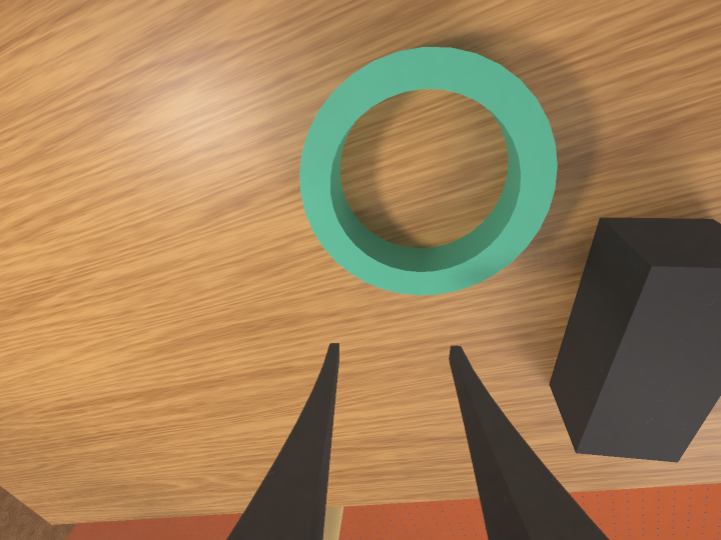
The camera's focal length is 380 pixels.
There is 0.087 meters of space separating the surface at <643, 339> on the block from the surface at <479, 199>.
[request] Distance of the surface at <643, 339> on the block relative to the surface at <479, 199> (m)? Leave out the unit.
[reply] 0.087
